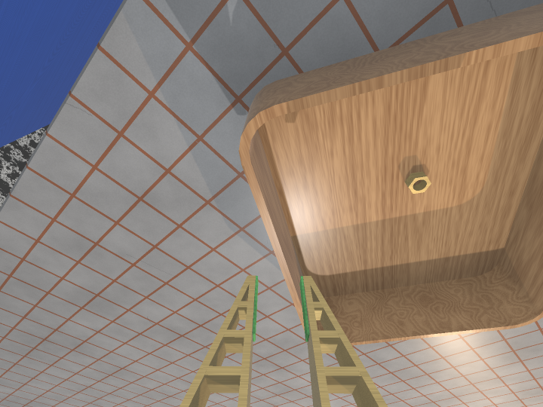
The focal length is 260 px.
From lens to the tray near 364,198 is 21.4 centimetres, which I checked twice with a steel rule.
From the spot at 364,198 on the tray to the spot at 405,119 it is 6.7 centimetres.
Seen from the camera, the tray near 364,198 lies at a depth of 21.4 centimetres.
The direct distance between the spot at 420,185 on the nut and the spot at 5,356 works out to 62.7 centimetres.
